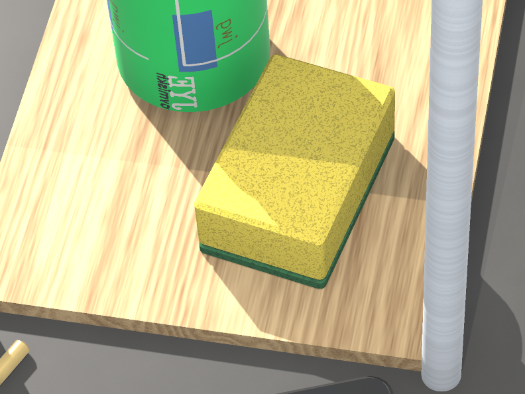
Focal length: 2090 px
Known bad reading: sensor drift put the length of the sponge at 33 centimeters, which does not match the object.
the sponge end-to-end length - 9.5 centimeters
